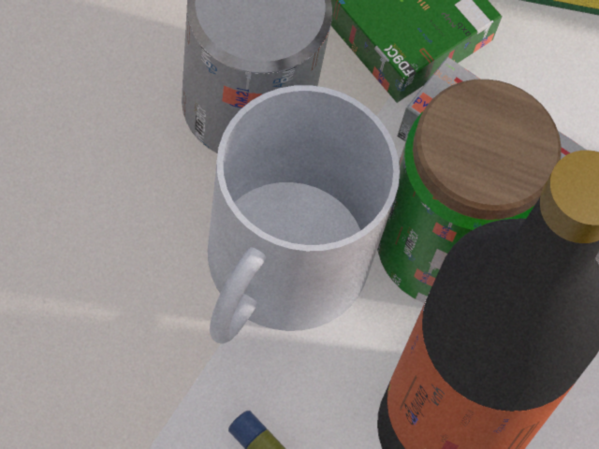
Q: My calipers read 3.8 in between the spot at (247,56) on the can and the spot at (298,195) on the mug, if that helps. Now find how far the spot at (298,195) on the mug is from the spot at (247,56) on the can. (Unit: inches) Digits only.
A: 3.8
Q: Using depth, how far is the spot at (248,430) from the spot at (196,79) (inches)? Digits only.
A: 6.1
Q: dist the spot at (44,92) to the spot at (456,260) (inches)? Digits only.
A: 10.9
